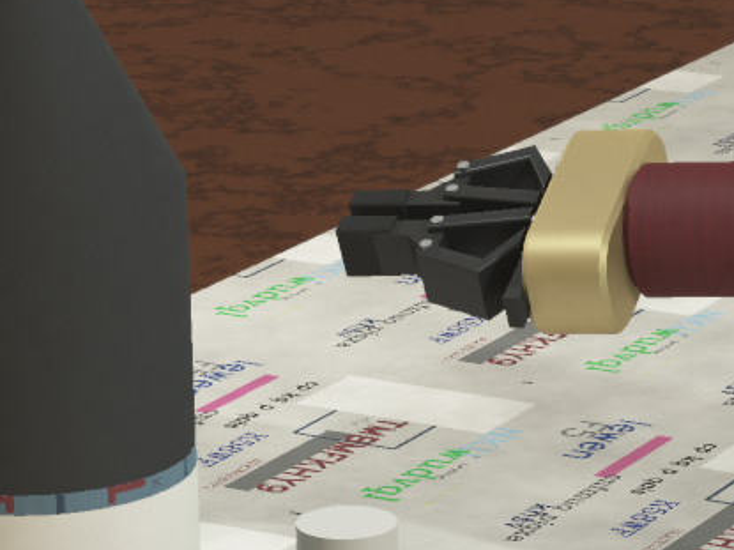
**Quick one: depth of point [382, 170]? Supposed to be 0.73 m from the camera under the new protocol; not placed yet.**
5.067 m.

